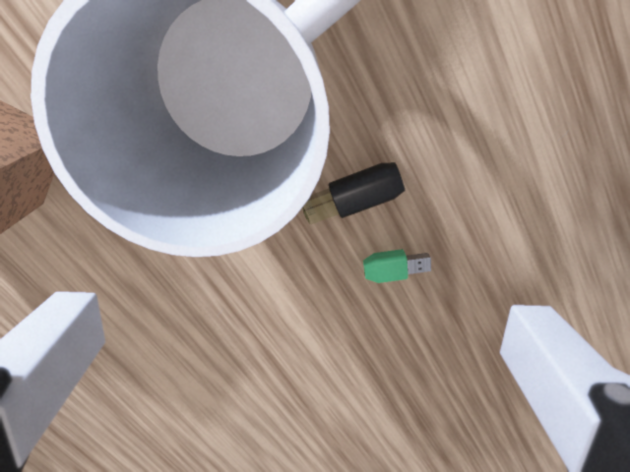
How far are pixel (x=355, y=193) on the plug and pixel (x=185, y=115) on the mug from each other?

8.2 cm

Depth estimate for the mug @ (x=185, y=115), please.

19.9 cm

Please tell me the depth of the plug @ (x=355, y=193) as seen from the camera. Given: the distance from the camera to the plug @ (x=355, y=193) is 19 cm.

19 cm

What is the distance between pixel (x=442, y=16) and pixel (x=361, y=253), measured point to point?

10.5 cm

